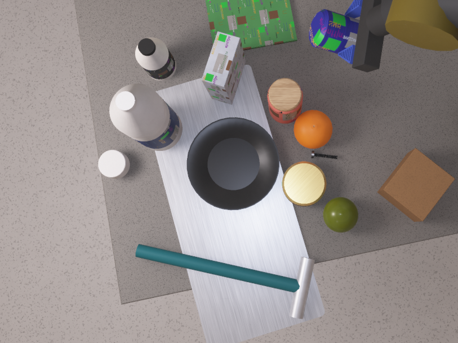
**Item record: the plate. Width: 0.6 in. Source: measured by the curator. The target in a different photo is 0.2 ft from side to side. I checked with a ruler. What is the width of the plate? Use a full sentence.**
I think there's been a mix-up: it looks like 0.6 ft, not 0.6 in.

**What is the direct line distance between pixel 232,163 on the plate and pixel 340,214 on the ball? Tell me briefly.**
About 0.8 ft.

